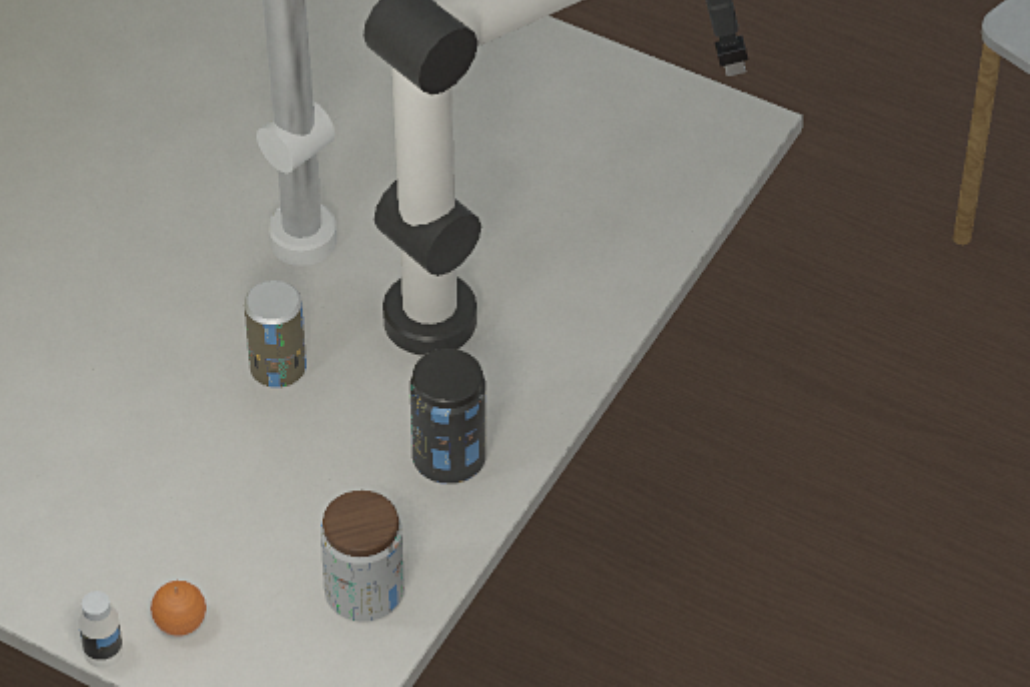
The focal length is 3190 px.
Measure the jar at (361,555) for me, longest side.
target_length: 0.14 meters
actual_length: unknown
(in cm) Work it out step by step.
Distance ≈ 343.1 cm
Edges: (359, 491), (364, 619)
Size in pixels = √((364 − 359)² + (619 − 491)²) = 128 px
Real size = distance × size in pixels / focal length = 343.1 × 128 / 3190 = 13.8 cm
